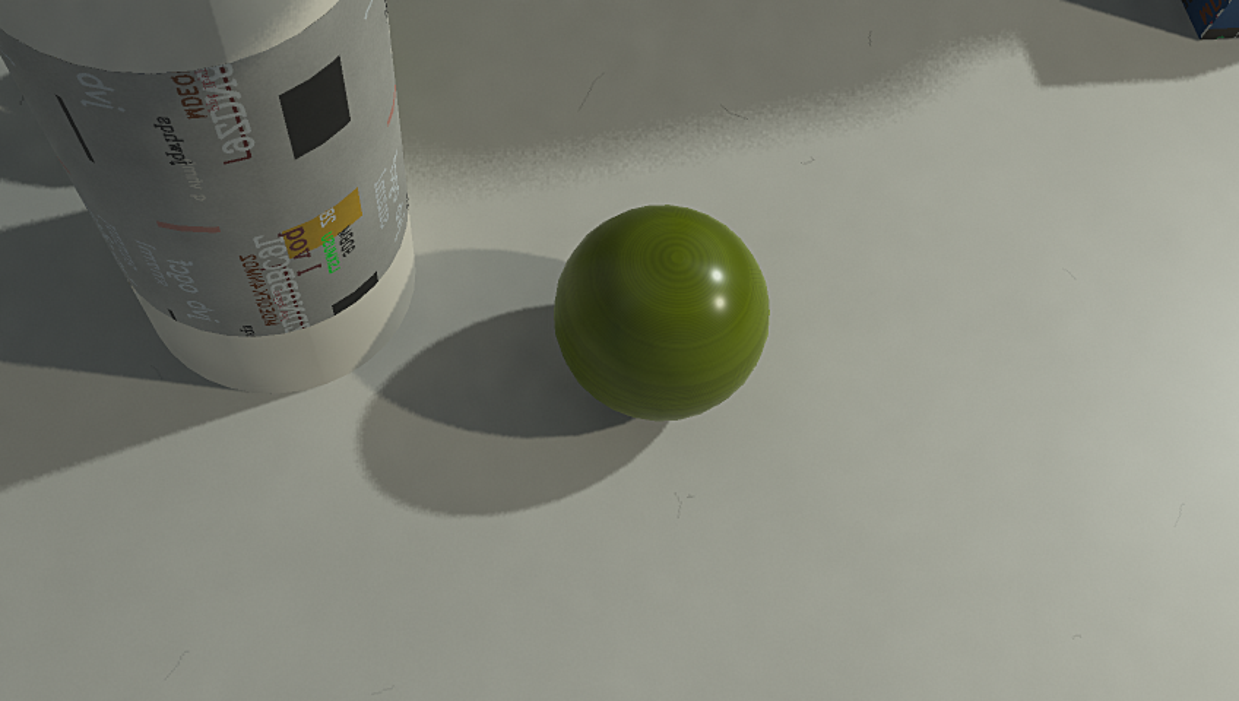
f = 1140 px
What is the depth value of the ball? approx. 320 mm
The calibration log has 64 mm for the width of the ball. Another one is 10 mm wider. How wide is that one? 74 mm
